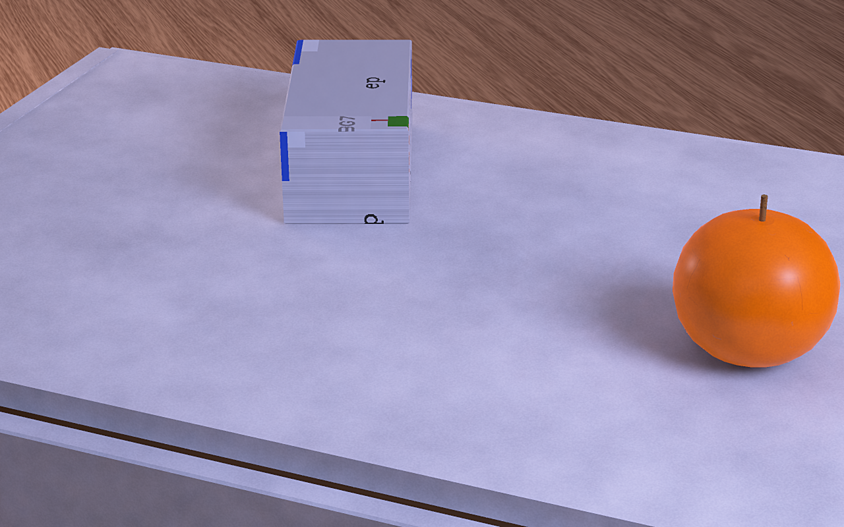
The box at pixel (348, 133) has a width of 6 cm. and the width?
6 cm.
